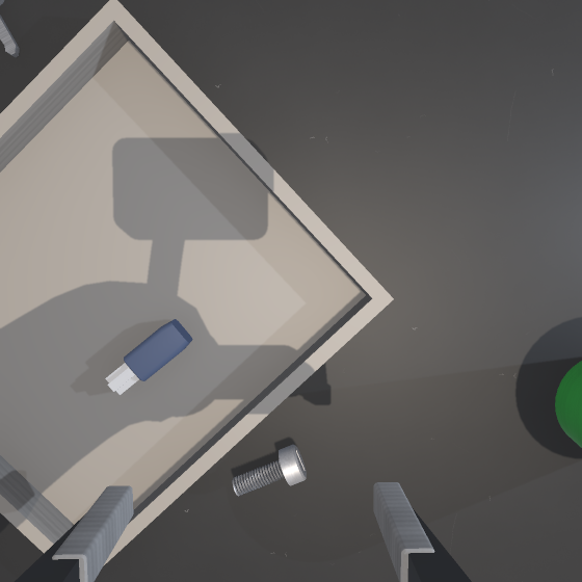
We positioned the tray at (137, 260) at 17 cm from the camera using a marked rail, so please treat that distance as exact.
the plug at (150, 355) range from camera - 16.4 cm
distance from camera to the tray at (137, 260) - 17 cm
